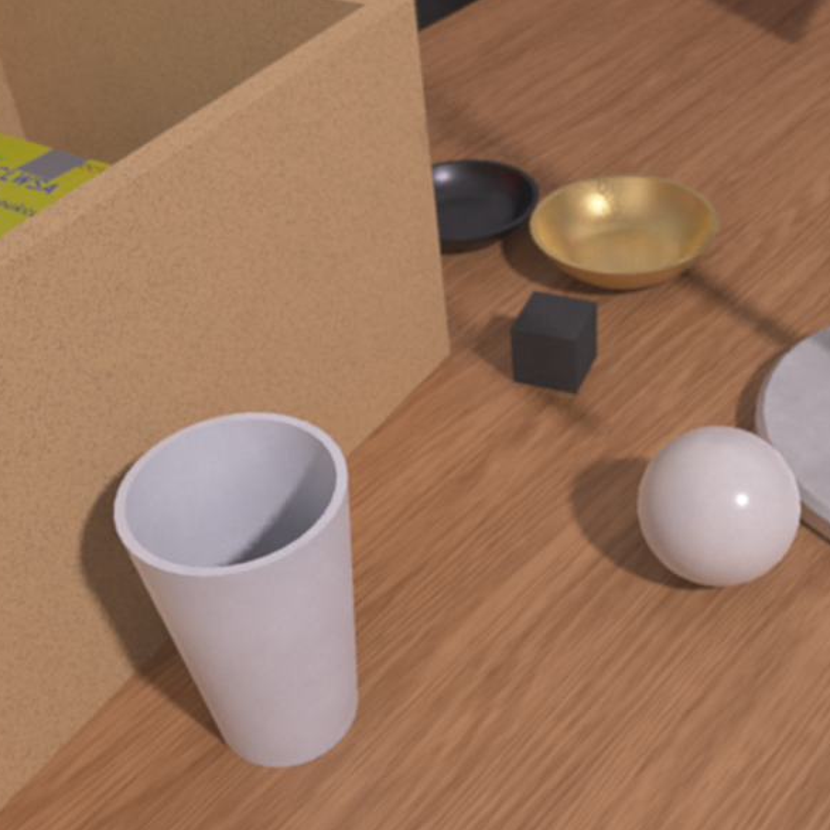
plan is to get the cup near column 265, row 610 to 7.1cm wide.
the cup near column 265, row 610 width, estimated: 5.8cm
